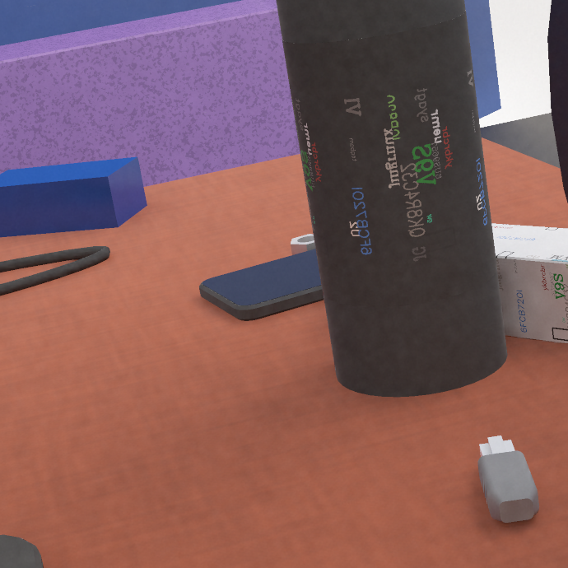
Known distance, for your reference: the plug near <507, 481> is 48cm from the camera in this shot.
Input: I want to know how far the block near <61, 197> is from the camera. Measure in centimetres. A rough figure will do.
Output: 97cm
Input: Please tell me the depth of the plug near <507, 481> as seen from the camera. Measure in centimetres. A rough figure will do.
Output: 48cm
